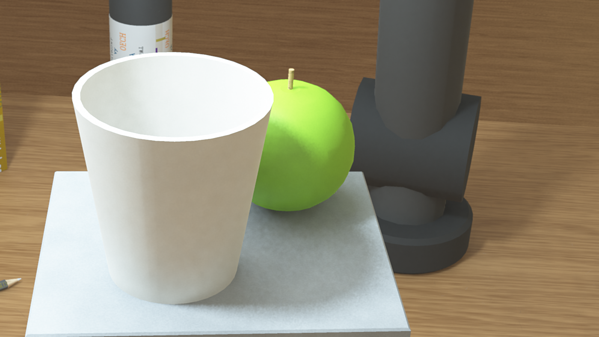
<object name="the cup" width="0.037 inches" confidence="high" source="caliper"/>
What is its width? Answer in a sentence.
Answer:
That 0.037 inches doesn't fit this picture. I'd estimate 2.9 inches.
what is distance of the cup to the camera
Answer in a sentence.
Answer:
It's 17 inches away.
